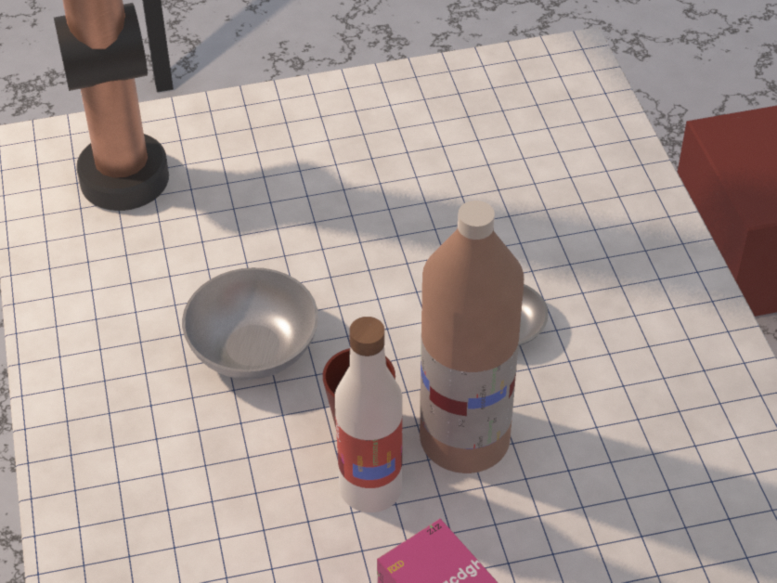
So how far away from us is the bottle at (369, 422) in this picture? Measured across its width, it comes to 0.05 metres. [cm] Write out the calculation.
Actual size = 5.0 cm (from the question)
Endpoints: (336, 414), (401, 414)
Size in the image = 401 − 336 = 65 px
Focal length ≈ 1540 px
Depth = focal length × actual size ÷ size in the image = 1540 × 5.0 ÷ 65 = 118.5 cm
